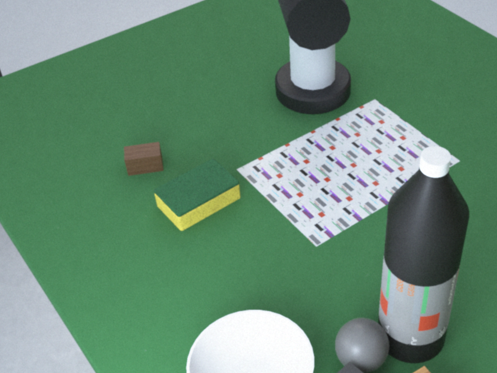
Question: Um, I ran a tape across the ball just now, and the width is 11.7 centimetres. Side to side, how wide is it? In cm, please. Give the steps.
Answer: Real size ≈ 11.7 cm, as given
Answer: 11.7 cm
